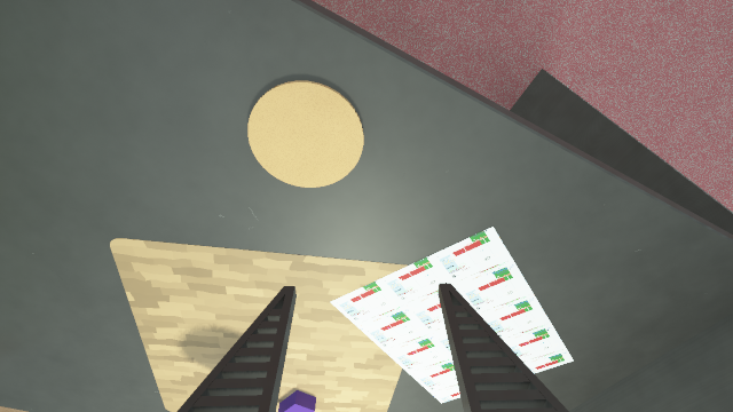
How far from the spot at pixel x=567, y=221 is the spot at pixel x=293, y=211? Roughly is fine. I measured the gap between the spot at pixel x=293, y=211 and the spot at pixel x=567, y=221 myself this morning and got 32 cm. 32 cm
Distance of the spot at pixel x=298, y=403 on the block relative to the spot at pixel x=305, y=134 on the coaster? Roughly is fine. 49 cm
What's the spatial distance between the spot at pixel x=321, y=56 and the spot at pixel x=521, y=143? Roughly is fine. 22 cm
